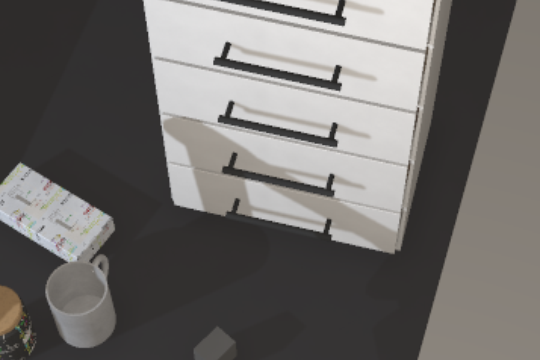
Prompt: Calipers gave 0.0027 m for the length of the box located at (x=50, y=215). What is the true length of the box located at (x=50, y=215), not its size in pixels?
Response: It looks closer to 0.19 m, so I'd double-check that 0.0027 m.

